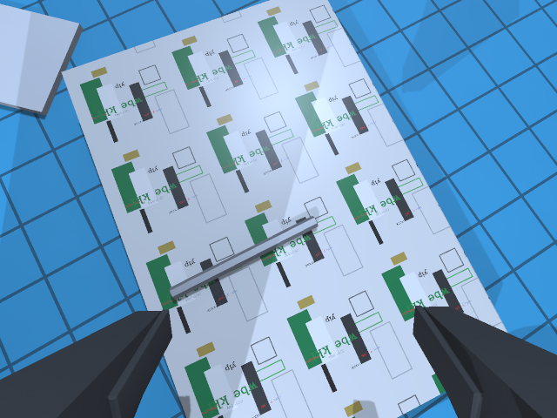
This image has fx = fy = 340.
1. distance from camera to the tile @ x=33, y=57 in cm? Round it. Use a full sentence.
The tile @ x=33, y=57 has a depth from the camera of 22 centimetres.
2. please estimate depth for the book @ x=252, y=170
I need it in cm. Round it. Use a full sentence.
The book @ x=252, y=170 has a depth from the camera of 18 centimetres.
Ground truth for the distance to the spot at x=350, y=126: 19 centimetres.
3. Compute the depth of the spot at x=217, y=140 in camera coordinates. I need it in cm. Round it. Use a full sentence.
Relative to the camera, the spot at x=217, y=140 sits at a depth of 18 centimetres.
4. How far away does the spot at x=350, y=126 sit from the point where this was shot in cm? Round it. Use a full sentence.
The spot at x=350, y=126 is at a depth of 19 centimetres.
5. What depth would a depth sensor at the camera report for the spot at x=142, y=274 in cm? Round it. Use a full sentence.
The range from the camera to the spot at x=142, y=274 is 17 centimetres.
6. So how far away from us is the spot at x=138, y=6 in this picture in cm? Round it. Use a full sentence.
Measured from the camera, the spot at x=138, y=6 is 23 centimetres away.
